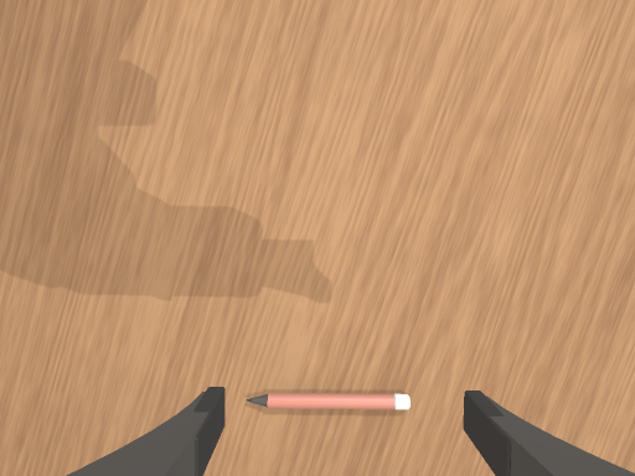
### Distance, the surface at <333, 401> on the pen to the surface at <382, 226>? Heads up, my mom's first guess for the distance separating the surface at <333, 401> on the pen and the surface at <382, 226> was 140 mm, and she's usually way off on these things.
From the surface at <333, 401> on the pen to the surface at <382, 226> it is 102 mm.

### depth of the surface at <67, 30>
The camera depth at the surface at <67, 30> is 223 mm.

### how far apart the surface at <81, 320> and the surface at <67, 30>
The distance from the surface at <81, 320> to the surface at <67, 30> is 160 mm.

